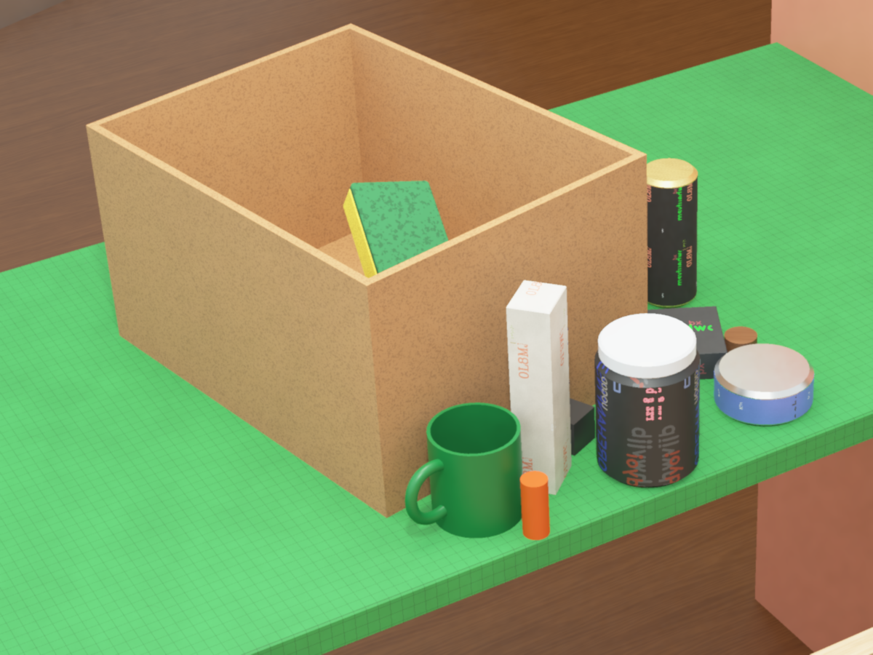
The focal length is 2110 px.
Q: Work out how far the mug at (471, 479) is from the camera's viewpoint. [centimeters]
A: 166 cm
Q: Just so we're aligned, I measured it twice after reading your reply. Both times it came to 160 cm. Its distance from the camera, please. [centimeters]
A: 160 cm
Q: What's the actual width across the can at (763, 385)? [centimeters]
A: 8 cm
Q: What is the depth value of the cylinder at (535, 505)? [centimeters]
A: 161 cm
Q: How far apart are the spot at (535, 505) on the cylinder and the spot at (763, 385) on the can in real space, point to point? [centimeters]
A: 24 cm
